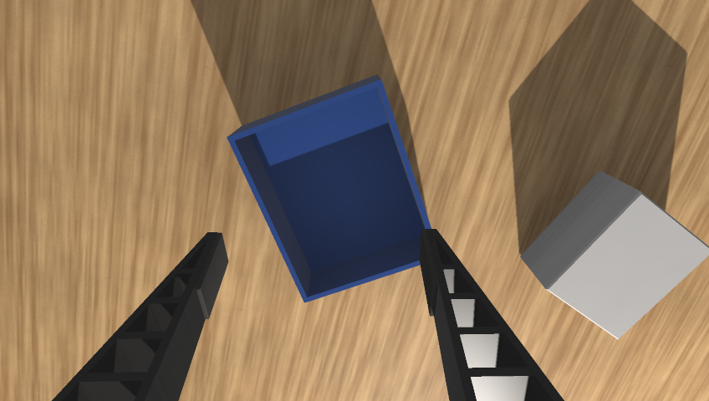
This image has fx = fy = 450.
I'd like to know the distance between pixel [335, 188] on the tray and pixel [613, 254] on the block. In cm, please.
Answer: A string stretched from pixel [335, 188] on the tray to pixel [613, 254] on the block would measure 15.5 centimeters.
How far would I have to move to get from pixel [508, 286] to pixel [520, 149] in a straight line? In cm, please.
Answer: The direct distance between pixel [508, 286] and pixel [520, 149] works out to 9.1 centimeters.
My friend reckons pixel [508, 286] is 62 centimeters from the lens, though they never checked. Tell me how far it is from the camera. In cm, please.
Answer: The depth of pixel [508, 286] is 29.2 centimeters.
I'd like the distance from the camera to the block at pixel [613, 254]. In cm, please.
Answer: The block at pixel [613, 254] has a depth from the camera of 23.9 centimeters.
